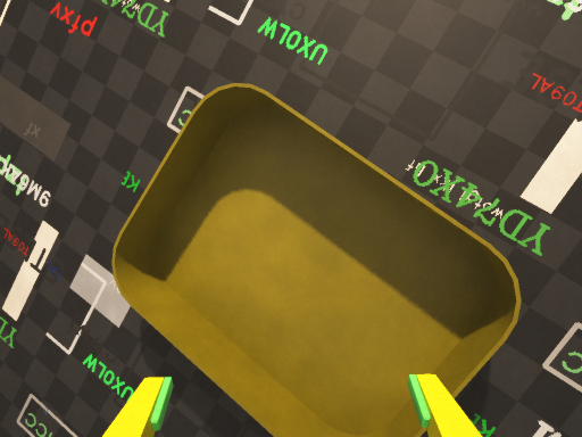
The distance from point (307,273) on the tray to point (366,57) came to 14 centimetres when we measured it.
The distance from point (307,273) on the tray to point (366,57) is 14 centimetres.
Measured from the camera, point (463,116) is 22.6 centimetres away.
